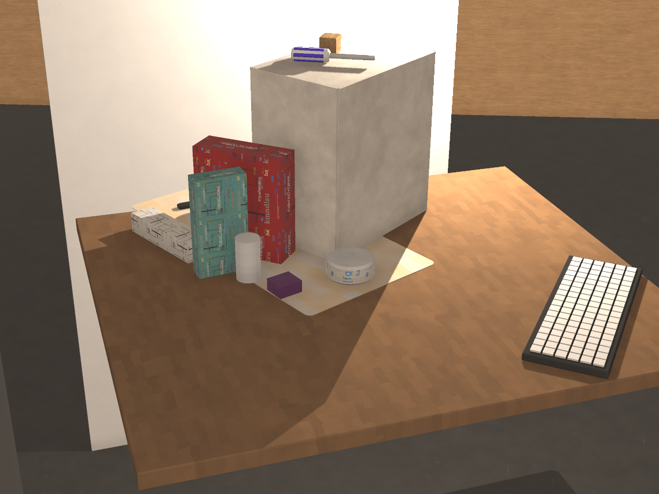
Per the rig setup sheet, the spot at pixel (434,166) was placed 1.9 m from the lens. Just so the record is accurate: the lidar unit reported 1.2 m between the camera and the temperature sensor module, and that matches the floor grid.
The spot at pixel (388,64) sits 1.34 m from the camera.
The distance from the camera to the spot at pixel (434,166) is 1.9 m.
